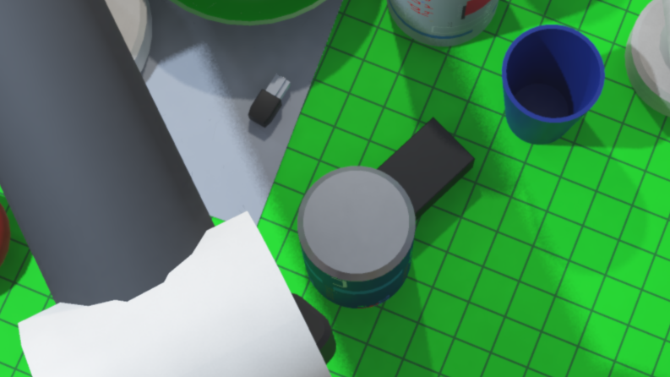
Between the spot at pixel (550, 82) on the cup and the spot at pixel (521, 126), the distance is 2.4 inches.
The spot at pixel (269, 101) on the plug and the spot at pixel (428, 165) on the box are 4.8 inches apart.
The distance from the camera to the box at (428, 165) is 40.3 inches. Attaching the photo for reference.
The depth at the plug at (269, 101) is 41.3 inches.
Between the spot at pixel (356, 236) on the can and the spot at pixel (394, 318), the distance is 4.6 inches.
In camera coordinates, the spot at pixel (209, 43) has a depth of 42.3 inches.
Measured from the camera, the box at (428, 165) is 40.3 inches away.
